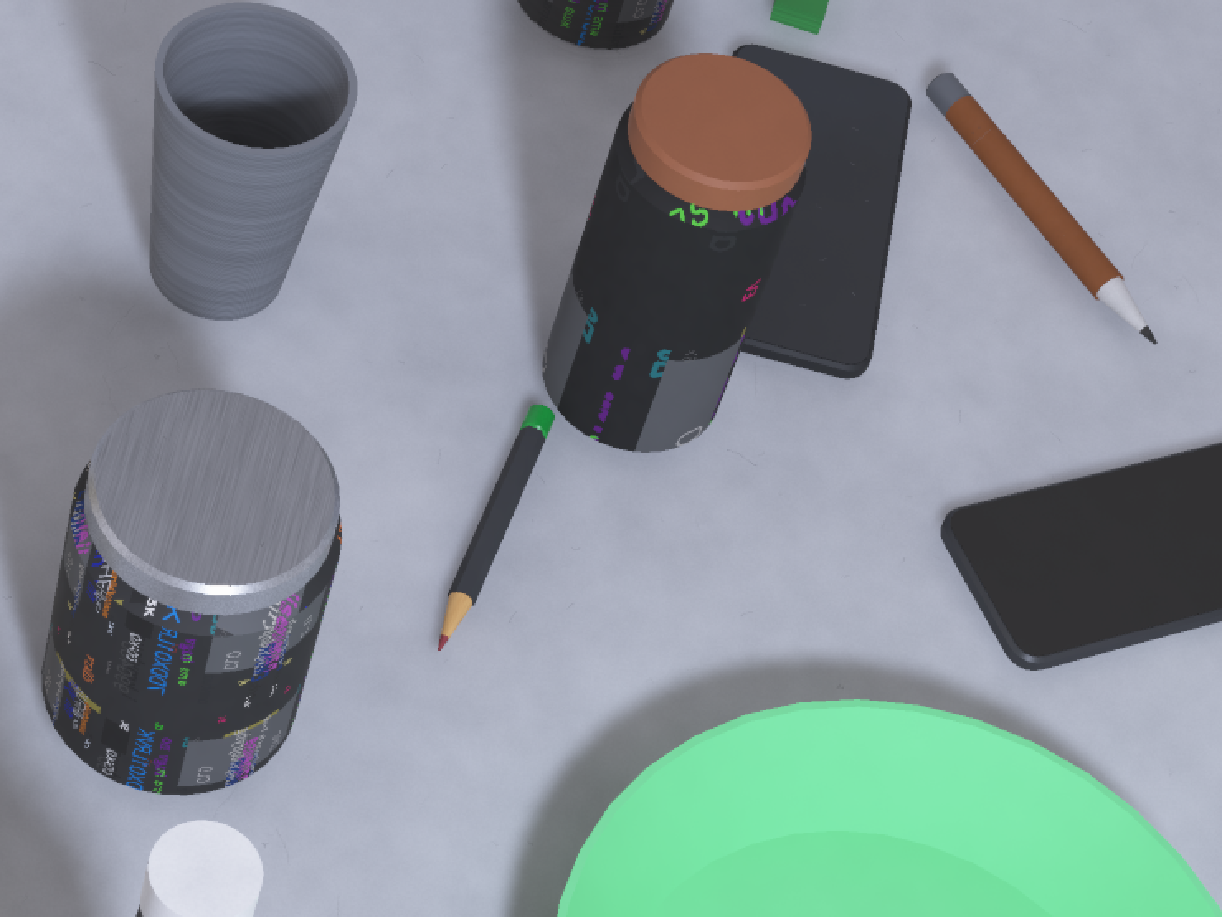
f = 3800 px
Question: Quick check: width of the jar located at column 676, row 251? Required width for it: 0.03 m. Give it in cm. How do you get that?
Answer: Depth ≈ 132.8 cm
Endpoints: (589, 220), (764, 285)
Size in the image = √((764 − 589)² + (285 − 220)²) = 187 px
Physical size = depth × size in the image ÷ focal length = 132.8 × 187 ÷ 3800 = 6.5 cm
